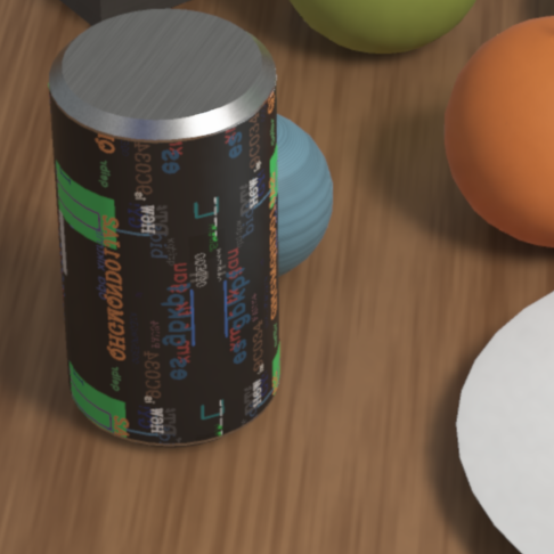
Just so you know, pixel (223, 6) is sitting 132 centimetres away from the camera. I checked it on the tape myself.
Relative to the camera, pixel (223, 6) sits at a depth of 132 centimetres.
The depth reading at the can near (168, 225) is 101 centimetres.
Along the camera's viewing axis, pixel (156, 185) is 100 centimetres out.
